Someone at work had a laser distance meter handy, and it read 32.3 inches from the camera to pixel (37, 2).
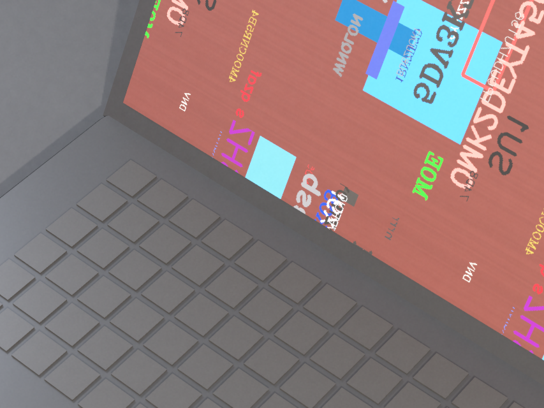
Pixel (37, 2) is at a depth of 32.3 inches.
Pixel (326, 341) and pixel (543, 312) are 3.5 inches apart.
